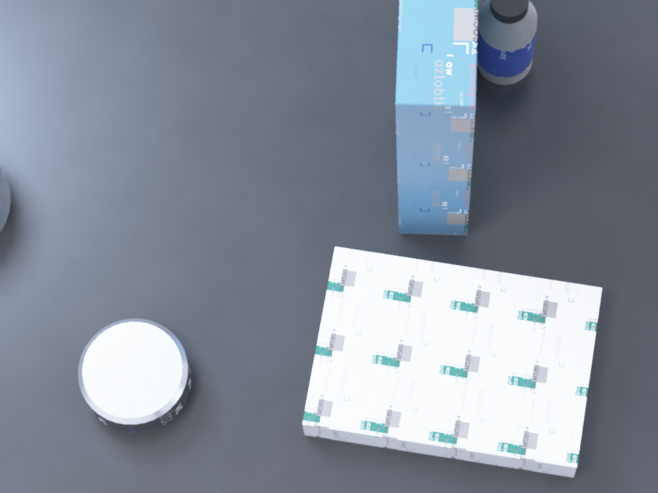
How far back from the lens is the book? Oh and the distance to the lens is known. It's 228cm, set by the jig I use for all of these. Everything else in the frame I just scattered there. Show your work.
Depth ≈ 228.0 cm, as given
No estimate is needed, so the answer is 228.0 cm.
